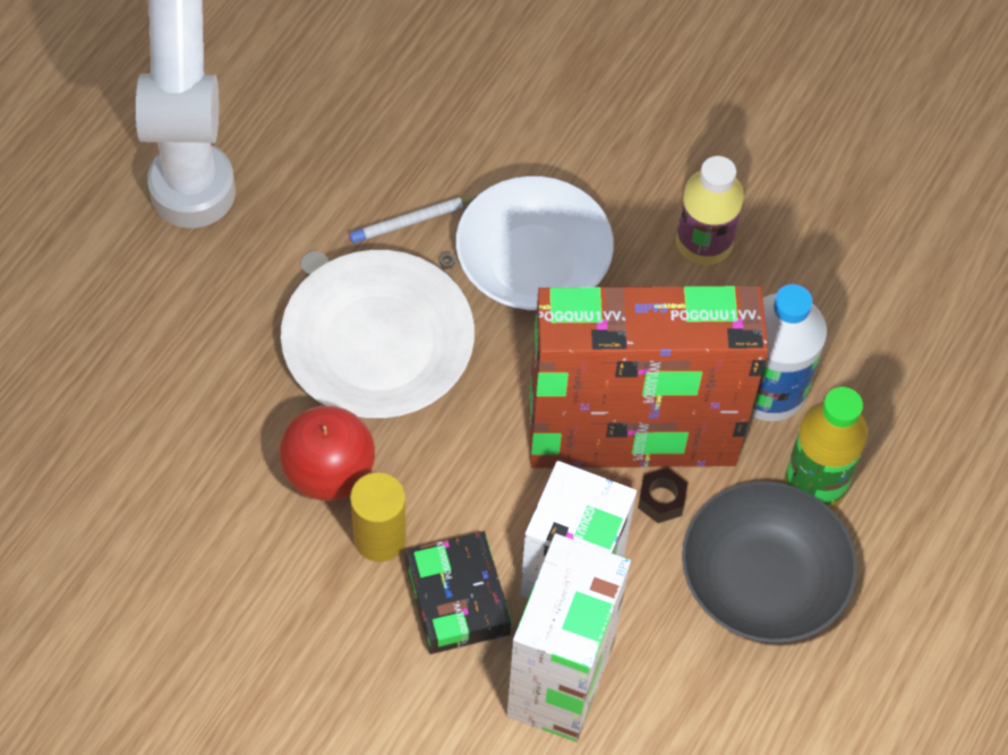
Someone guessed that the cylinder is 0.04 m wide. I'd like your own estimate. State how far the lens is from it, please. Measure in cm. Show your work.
Real size ≈ 4.3 cm
Edges: (353, 518), (405, 516)
Size in pixels = sqrt((405 - 353)^2 + (518 - 516)^2) = 52 px
Focal length ≈ 2140 px
Distance from the camera = focal length * real size / size in pixels = 2140 * 4.3 / 52 = 177.0 cm
